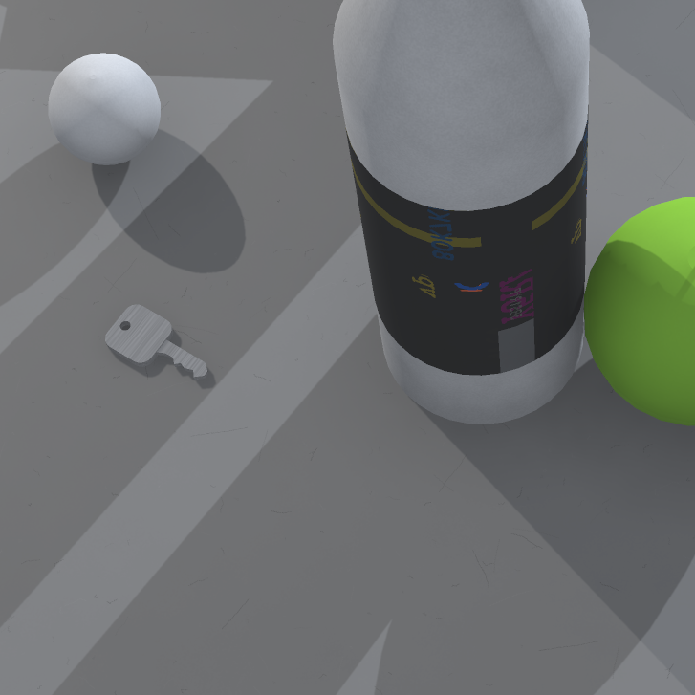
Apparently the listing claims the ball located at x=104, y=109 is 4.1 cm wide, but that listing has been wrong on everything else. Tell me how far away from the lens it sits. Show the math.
Real size ~ 4.2 cm
Endpoints: (64, 68), (143, 148)
Size in the image = sqrt((143 - 64)**2 + (148 - 68)**2) = 112 px
Focal length ~ 2060 px
Depth = focal length * real size / size in the image = 2060 * 4.2 / 112 = 77.2 cm
